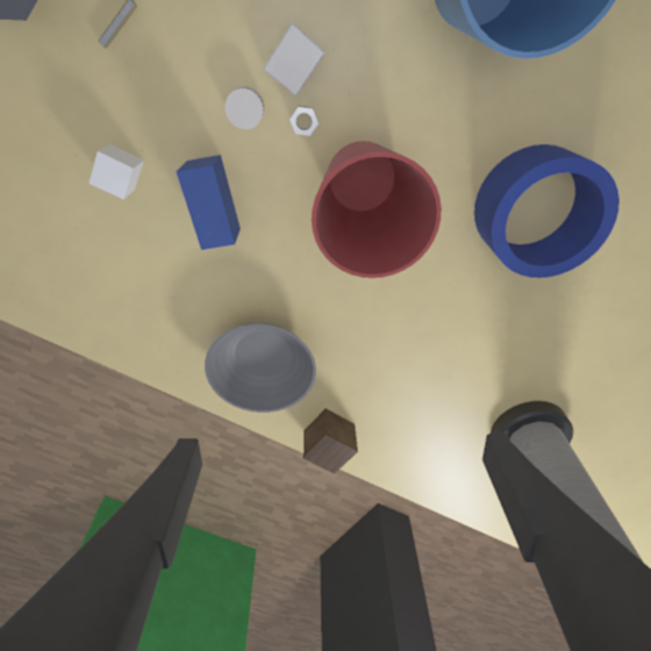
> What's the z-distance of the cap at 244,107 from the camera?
Approximately 35 cm.
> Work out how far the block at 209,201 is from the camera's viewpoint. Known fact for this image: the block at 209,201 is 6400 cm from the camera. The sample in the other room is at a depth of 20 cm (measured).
6400 cm can't be right. It looks like about 36.3 cm.
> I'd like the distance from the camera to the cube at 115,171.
Approximately 35.9 cm.
